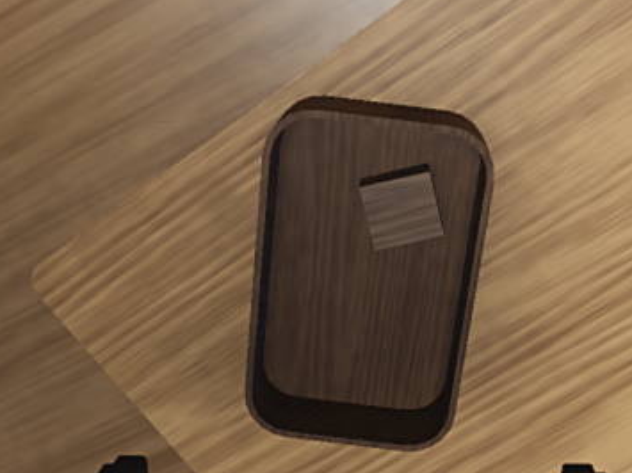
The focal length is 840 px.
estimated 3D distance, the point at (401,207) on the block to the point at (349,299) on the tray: 4.8 cm
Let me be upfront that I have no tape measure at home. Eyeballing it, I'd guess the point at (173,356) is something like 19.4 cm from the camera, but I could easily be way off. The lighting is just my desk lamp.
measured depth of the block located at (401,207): 29.5 cm
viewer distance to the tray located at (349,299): 32.3 cm
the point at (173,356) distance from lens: 34.2 cm
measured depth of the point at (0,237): 33.4 cm
